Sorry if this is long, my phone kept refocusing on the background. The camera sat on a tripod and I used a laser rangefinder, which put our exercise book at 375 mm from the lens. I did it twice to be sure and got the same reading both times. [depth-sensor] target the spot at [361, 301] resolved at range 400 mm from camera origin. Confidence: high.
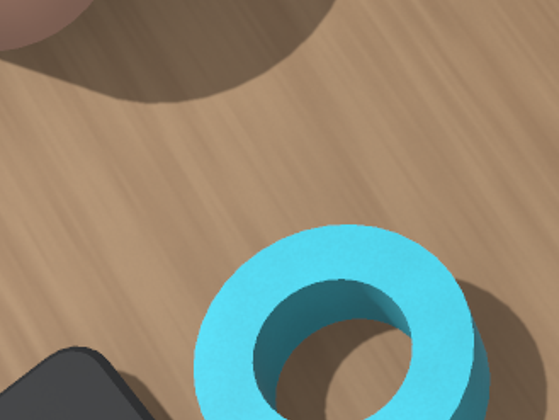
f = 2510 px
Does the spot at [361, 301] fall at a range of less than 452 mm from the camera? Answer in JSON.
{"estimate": true}

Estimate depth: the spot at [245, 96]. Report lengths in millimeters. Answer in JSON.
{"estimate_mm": 431}

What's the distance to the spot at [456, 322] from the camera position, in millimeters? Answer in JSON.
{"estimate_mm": 385}

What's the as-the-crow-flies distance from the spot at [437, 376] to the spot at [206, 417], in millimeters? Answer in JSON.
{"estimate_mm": 36}

